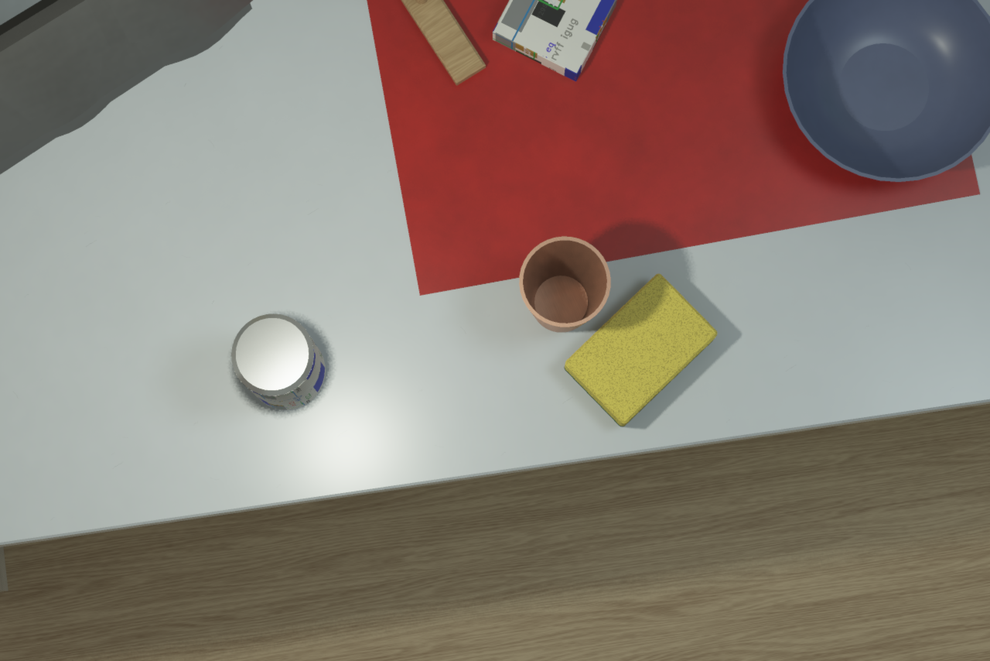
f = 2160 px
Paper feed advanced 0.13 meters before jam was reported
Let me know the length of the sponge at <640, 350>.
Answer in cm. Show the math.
Distance ~ 180.9 cm
Edge pixels: (591, 396), (688, 303)
Apparent size = sqrt((688 - 591)**2 + (396 - 303)**2) = 134 px
Physical size = distance * apparent size / focal length = 180.9 * 134 / 2160 = 11.2 cm
